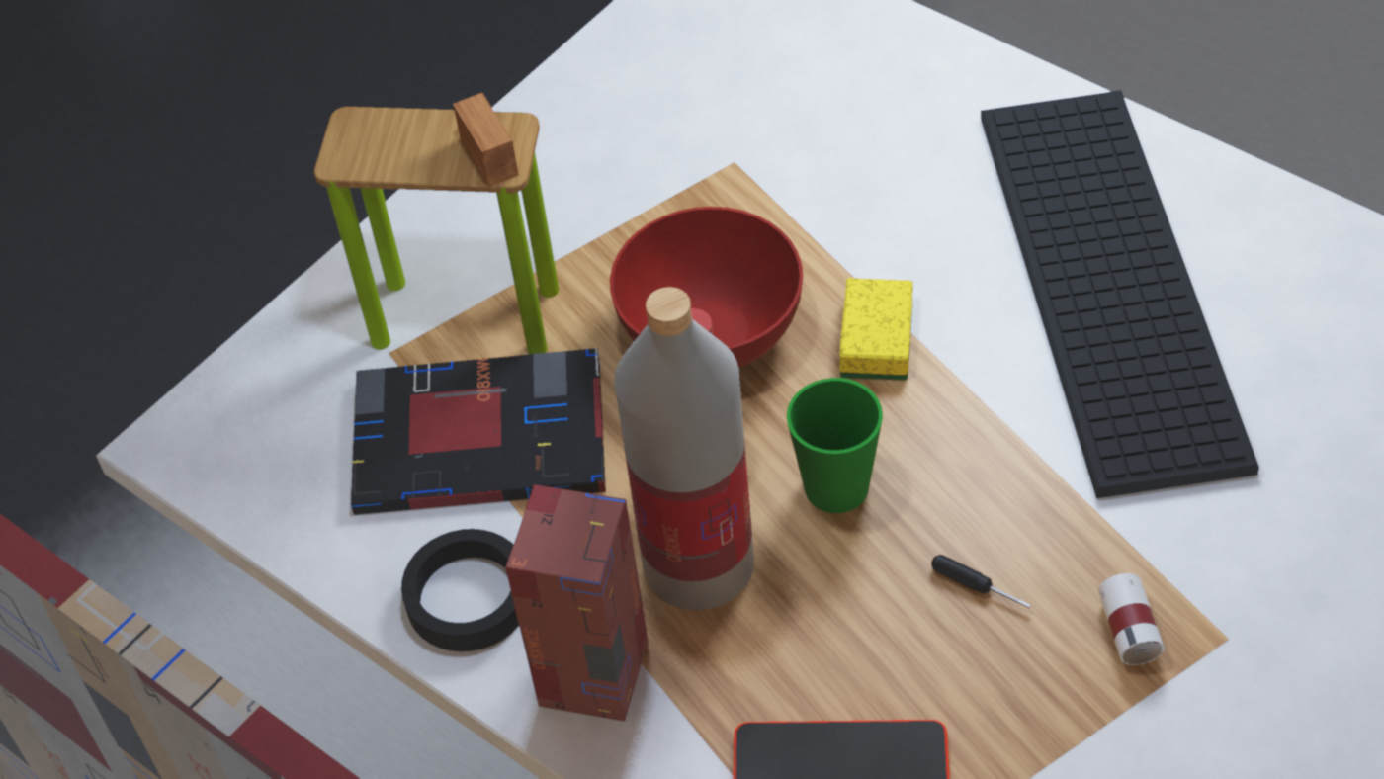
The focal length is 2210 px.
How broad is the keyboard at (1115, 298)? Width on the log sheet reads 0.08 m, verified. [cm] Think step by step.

Real size = 8.0 cm (your figure)
No estimate is needed, so the answer is 8.0 cm.
